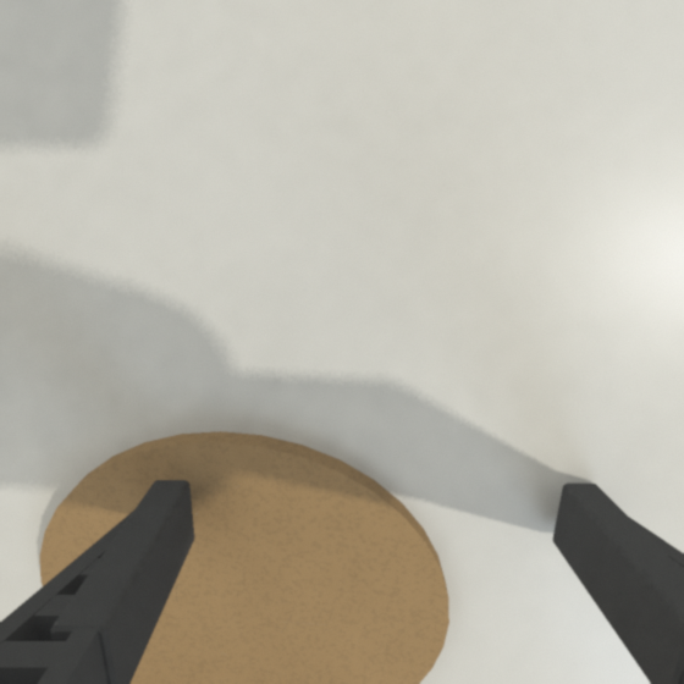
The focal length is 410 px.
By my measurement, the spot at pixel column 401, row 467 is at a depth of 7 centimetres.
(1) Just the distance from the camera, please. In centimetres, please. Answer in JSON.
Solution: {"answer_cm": 7}
